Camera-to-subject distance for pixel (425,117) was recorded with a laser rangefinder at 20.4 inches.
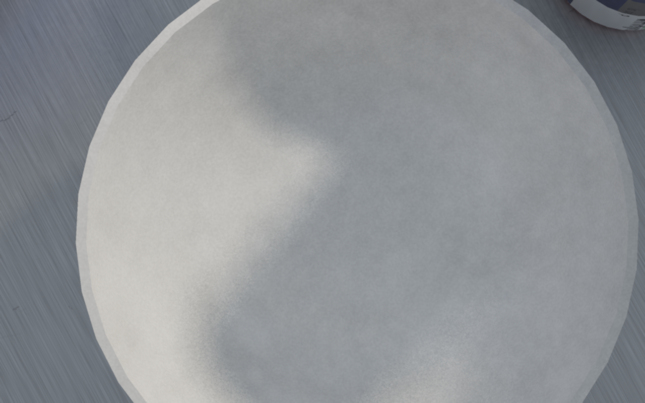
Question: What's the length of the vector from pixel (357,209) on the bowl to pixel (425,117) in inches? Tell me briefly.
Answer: Straight line: 1.1 inches.

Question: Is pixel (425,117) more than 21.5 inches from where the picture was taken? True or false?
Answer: false

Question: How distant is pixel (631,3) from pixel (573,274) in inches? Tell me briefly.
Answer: 2.7 inches

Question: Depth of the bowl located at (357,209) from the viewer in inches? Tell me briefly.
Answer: 20.4 inches.

